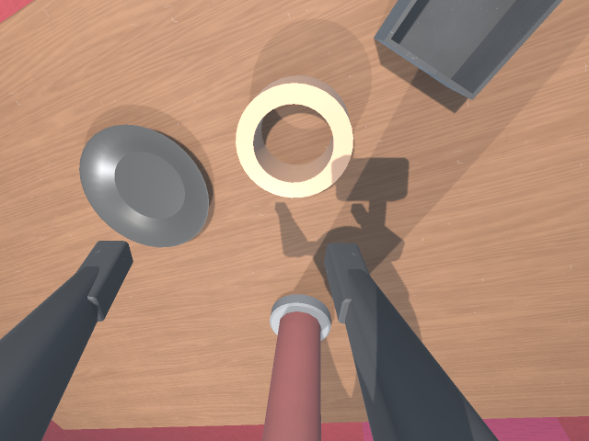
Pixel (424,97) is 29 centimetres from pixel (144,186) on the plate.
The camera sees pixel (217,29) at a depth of 26.1 centimetres.
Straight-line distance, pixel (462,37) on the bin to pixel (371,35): 6.6 centimetres.
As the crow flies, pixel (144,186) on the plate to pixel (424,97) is 29 centimetres.
